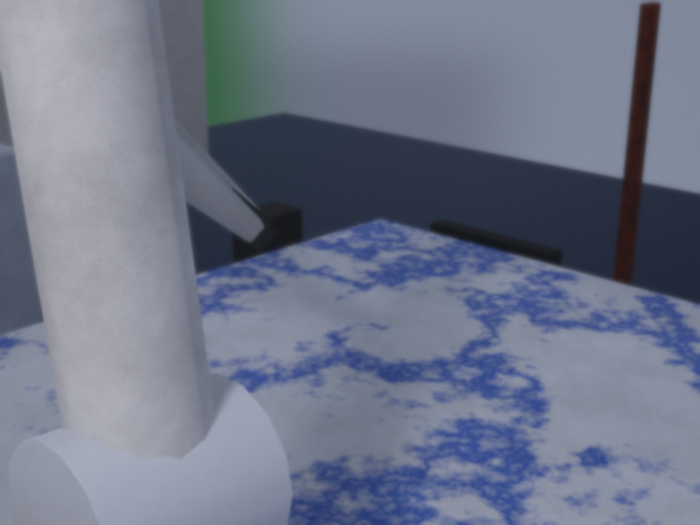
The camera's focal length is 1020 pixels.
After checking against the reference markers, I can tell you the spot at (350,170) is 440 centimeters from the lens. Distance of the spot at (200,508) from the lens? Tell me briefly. The depth is 36.4 centimeters.
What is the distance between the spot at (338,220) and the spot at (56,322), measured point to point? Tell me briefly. Straight line: 334 centimeters.
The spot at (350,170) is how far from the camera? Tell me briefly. It's 440 centimeters away.
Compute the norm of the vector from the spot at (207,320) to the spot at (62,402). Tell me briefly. 50.1 centimeters
